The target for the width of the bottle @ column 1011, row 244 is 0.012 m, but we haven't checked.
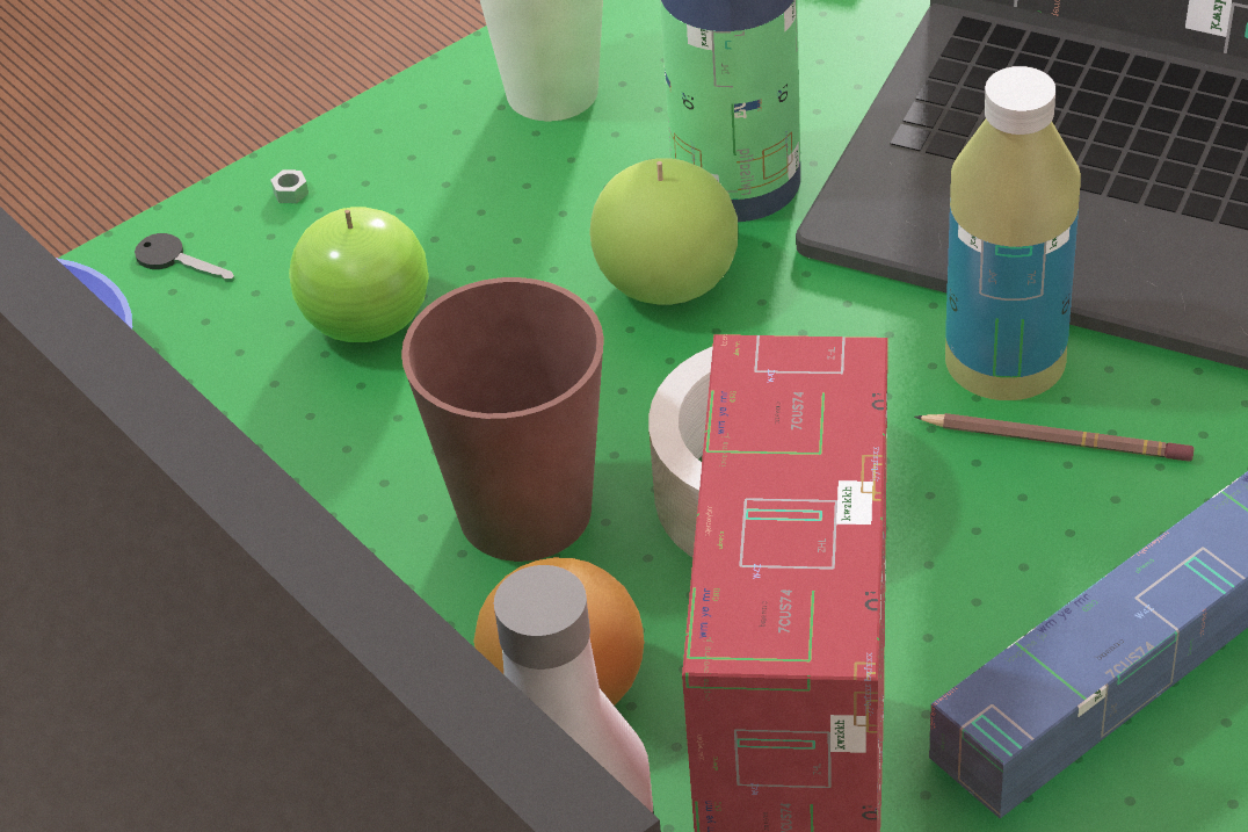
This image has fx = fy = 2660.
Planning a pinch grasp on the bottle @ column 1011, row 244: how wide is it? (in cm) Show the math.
Distance from the camera: about 118.1 cm
Endpoints: (949, 230), (1076, 236)
Apparent size = sqrt((1076 - 949)^2 + (236 - 230)^2) = 127 px
Physical size = distance from the camera * apparent size / focal length = 118.1 * 127 / 2660 = 5.6 cm
